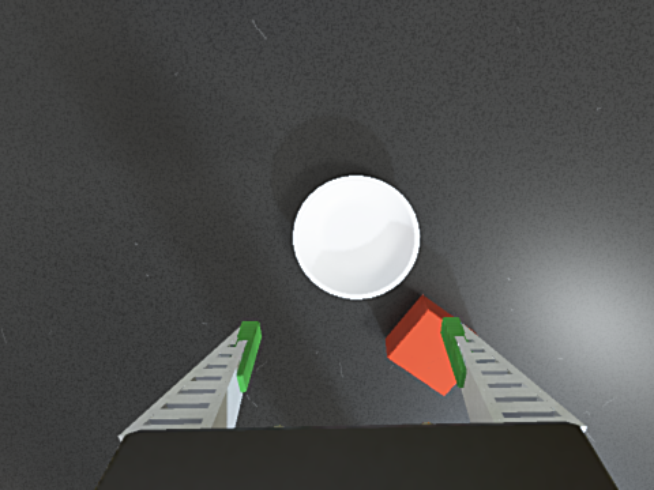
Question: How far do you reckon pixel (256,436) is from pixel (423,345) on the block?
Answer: They're about 19 cm apart.

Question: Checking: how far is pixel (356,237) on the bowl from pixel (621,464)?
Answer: They're about 30 cm apart.

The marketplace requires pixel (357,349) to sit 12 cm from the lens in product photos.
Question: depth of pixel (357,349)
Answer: I'd say 29 cm.

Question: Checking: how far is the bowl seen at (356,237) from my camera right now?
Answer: I'd estimate 26 cm.

